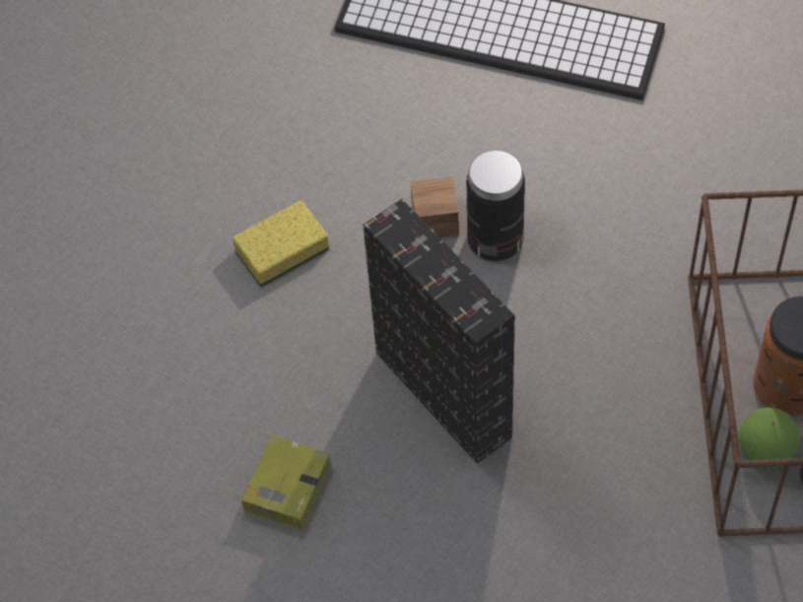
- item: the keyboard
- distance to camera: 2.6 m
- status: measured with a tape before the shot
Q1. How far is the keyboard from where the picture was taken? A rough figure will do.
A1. That's 2.6 m.

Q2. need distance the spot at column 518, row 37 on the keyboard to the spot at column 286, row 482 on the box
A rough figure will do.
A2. I get 0.7 m.

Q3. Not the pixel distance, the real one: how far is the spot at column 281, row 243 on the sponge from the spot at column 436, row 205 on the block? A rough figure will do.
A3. I get 0.2 m.

